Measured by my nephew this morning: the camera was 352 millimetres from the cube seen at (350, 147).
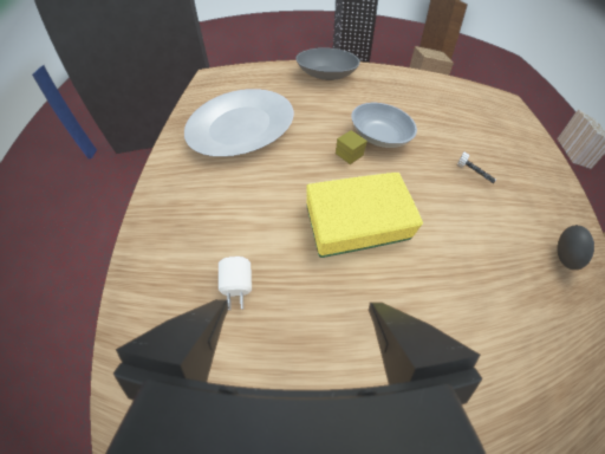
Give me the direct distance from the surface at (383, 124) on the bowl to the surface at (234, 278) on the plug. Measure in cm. About 36.1 centimeters
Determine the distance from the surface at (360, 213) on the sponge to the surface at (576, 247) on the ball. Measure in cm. About 36.9 centimeters
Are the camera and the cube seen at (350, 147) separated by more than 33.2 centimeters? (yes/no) Yes
